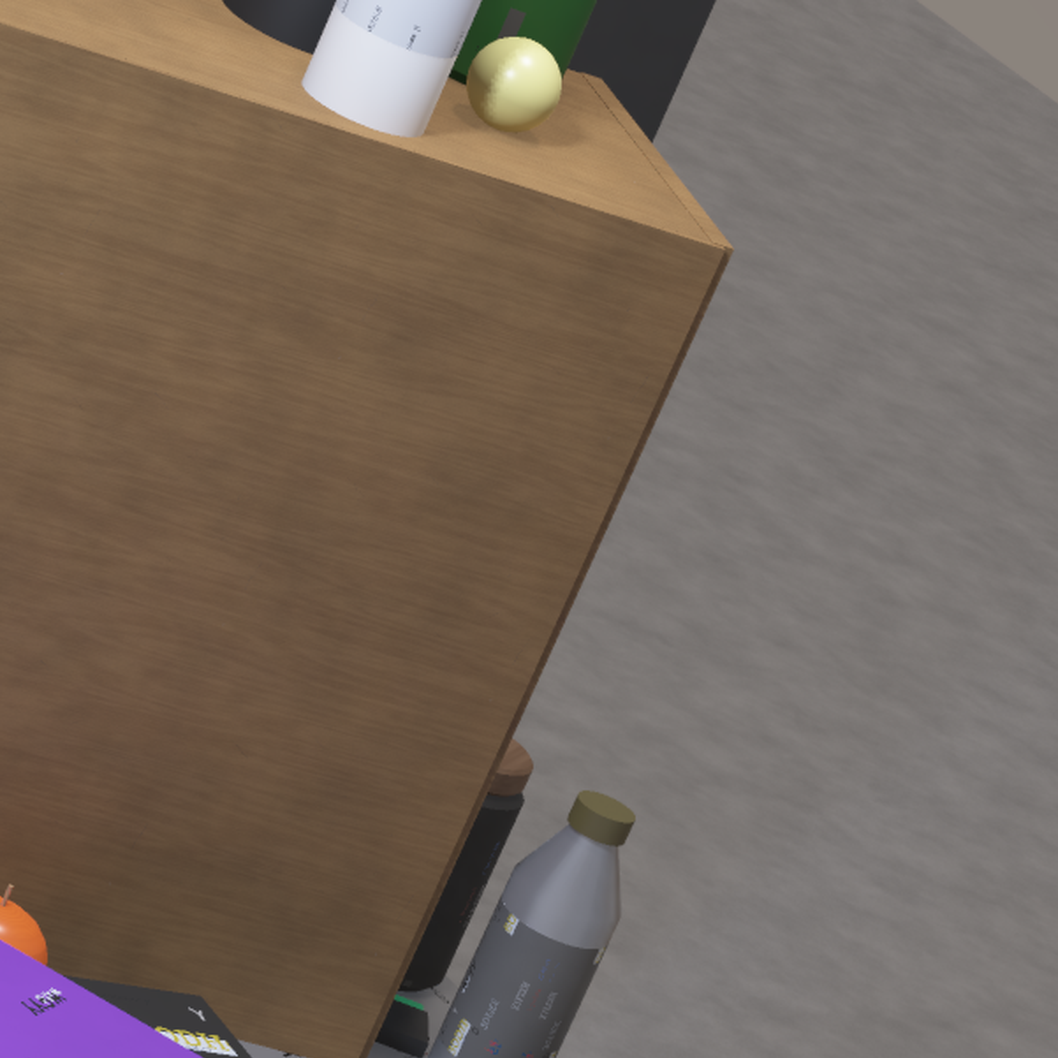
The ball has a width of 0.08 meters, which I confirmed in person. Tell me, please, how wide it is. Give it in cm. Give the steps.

Real size: about 8.0 cm (as stated)
Answer: 8.0 cm
